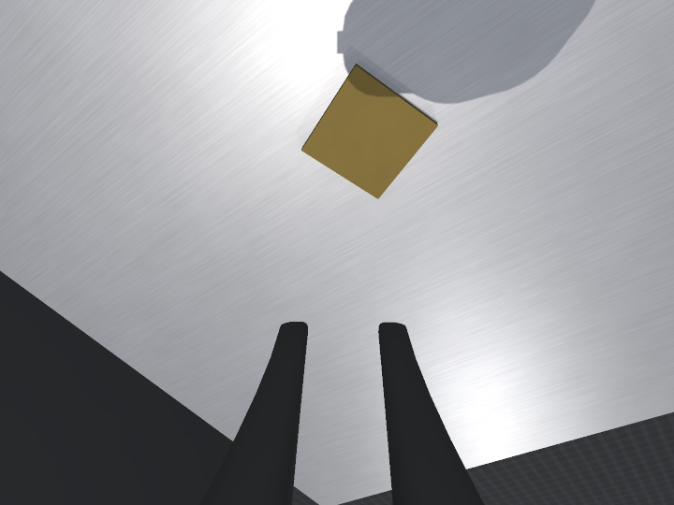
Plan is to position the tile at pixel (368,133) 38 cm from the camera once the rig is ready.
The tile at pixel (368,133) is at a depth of 29.8 cm.
